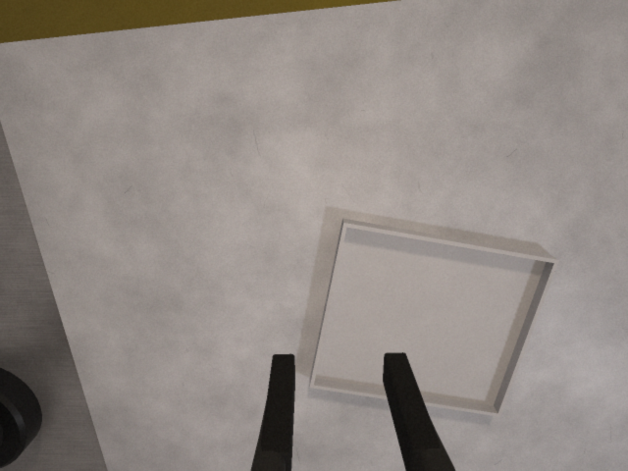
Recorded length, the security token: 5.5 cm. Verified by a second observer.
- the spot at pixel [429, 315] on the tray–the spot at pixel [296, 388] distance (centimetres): 12.2
